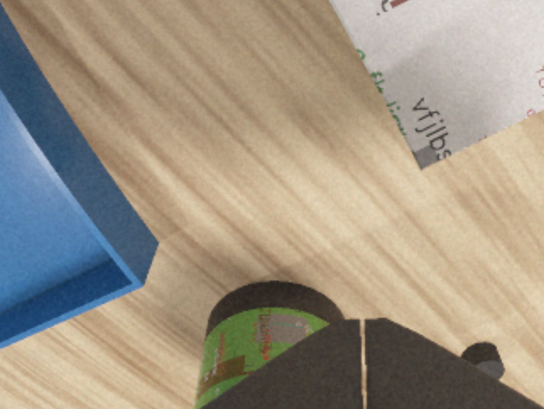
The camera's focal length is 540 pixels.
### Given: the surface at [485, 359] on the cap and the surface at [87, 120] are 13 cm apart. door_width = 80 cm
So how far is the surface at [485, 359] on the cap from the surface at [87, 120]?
I get 13 cm.

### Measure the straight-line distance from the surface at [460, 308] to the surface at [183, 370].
It comes to 8.8 cm.

